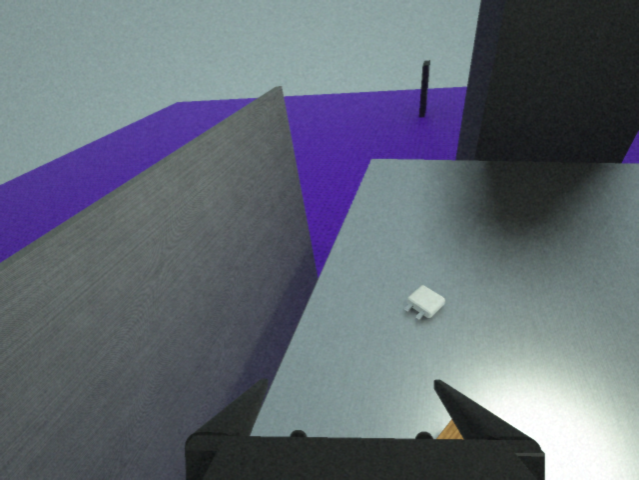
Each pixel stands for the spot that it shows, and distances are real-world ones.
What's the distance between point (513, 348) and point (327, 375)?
0.265 m
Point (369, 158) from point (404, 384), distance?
2.445 m
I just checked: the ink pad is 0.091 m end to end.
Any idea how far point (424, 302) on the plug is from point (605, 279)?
0.302 m
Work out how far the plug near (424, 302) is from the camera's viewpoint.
0.487 m
